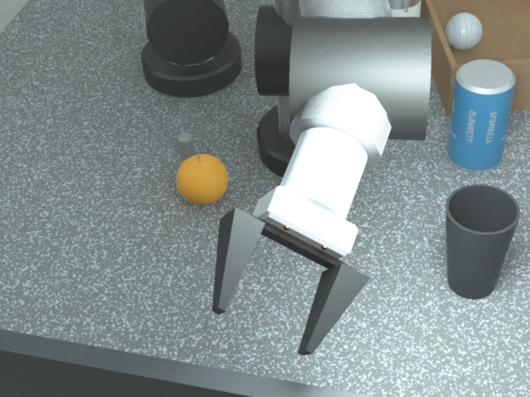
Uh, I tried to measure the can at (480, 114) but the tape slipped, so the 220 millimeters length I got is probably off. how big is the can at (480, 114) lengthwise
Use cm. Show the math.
Distance ≈ 101.0 cm
Edges: (472, 171), (488, 59)
Apparent span = sqrt((488 - 472)^2 + (171 - 59)^2) = 113 px
Focal length ≈ 860 px
Actual span = distance * apparent span / focal length = 101.0 * 113 / 860 = 13.3 cm
